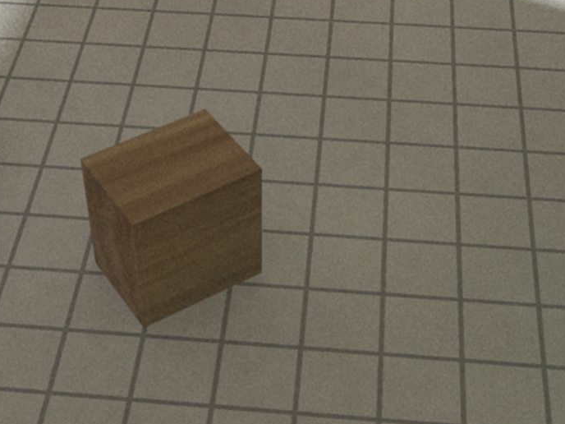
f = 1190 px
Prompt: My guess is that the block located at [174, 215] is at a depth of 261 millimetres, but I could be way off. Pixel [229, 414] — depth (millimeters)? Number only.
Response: 269

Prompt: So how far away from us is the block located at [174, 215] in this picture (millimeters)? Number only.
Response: 268

